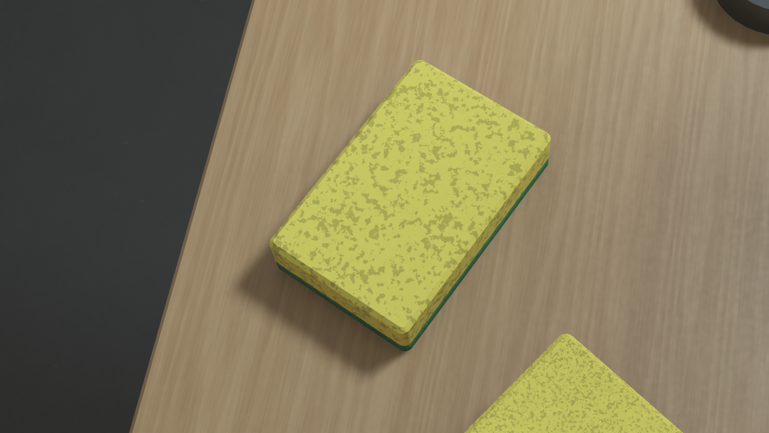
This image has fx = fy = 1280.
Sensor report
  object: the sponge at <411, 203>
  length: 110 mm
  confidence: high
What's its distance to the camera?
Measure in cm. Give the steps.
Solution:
Real size = 11.0 cm (your figure)
Opposite edges: (333, 304), (486, 97)
Apparent size = sqrt((486 - 333)^2 + (304 - 97)^2) = 257 px
Depth = focal length * real size / apparent size = 1280 * 11.0 / 257 = 54.8 cm
